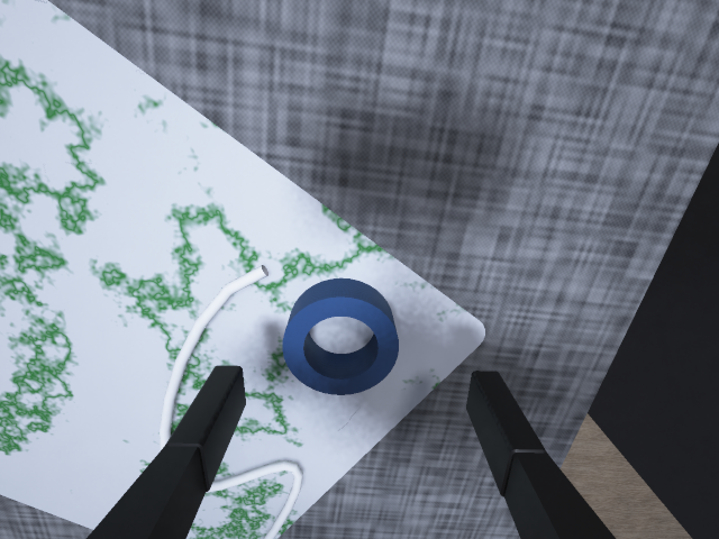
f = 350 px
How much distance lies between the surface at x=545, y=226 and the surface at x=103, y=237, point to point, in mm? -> 189
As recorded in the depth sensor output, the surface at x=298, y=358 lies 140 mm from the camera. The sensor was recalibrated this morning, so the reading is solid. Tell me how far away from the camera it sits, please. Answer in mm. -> 140
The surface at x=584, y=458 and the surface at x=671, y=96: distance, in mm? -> 1245
